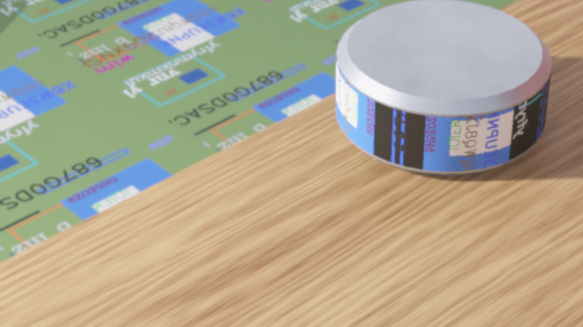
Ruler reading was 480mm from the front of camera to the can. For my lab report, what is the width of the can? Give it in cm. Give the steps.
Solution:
Distance from the camera ≈ 48.0 cm (from the question)
Edge pixels: (336, 84), (548, 90)
Size in the image = √((548 - 336)² + (90 - 84)²) = 212 px
Focal length ≈ 1360 px
Actual size = distance from the camera × size in the image / focal length = 48.0 × 212 / 1360 = 7.5 cm
